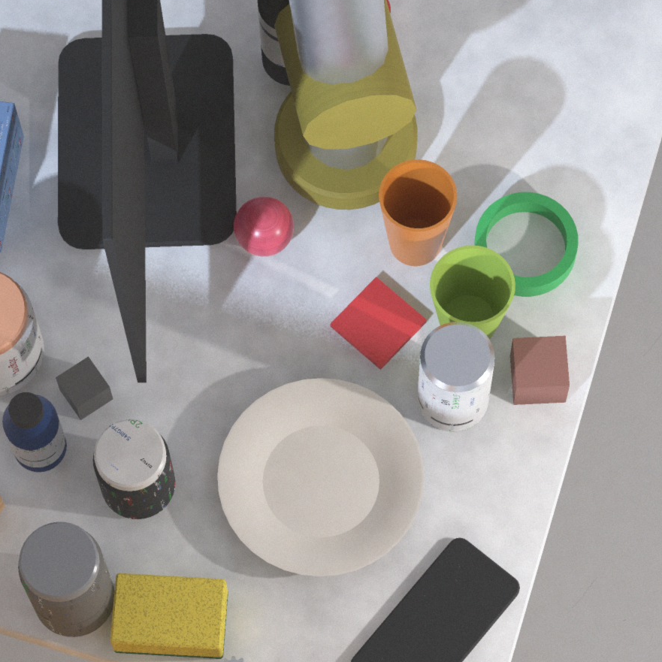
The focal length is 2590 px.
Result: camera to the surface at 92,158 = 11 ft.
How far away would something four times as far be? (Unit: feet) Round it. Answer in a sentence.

That comes to 44 ft.

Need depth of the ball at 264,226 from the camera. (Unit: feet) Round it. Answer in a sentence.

The camera is 11 ft from the ball at 264,226.

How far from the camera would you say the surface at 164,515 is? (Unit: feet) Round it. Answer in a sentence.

That's 11 ft.

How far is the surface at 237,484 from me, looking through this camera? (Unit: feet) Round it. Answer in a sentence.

It's 10 ft away.

